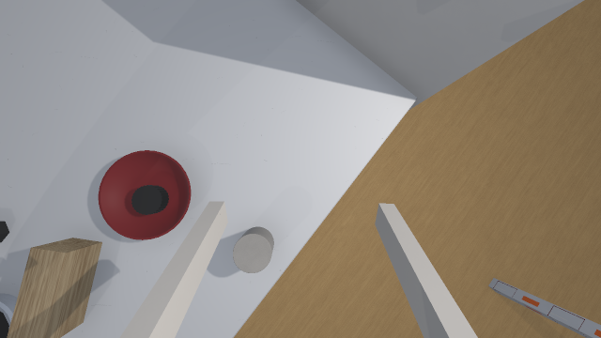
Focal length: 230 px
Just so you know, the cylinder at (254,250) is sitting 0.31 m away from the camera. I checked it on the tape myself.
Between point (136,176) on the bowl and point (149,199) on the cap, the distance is 0.051 m.
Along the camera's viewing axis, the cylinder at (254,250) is 0.31 m out.
